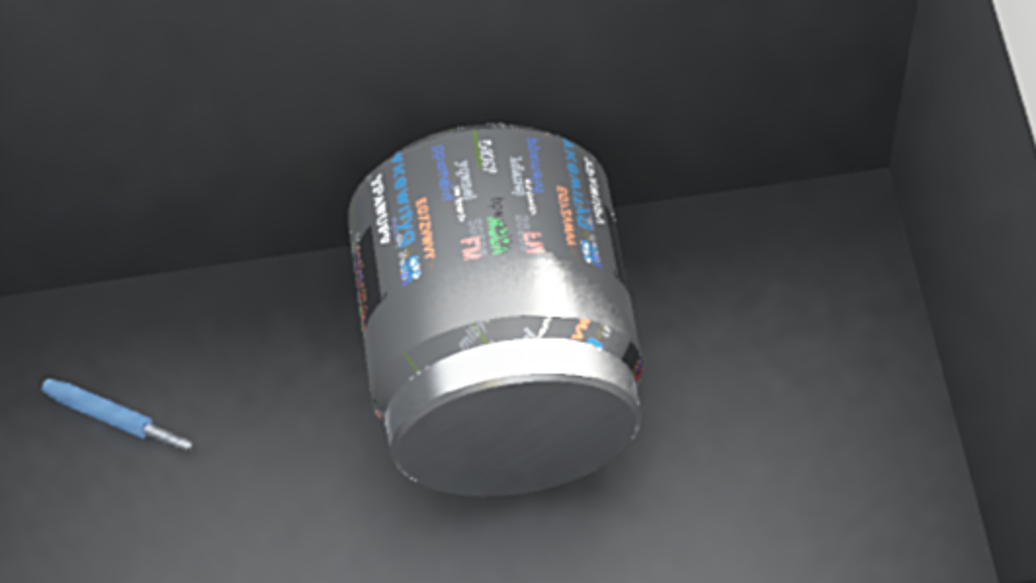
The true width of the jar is 85 mm.
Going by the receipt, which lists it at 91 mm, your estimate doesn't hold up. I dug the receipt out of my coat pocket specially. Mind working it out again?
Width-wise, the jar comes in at 91 mm.
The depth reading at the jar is 714 mm.
